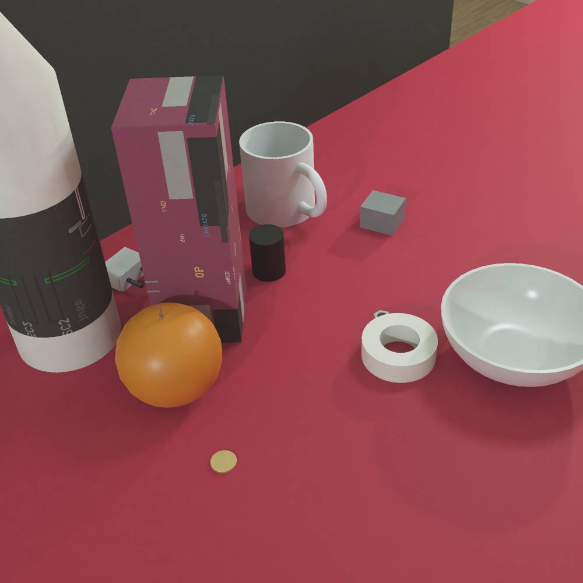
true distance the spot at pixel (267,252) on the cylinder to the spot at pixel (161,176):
167 millimetres
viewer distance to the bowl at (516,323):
642 millimetres
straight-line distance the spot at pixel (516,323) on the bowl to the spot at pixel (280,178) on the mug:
256 millimetres
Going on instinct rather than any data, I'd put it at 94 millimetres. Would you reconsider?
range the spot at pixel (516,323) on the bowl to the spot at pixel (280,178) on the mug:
256 millimetres
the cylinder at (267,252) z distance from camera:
683 millimetres
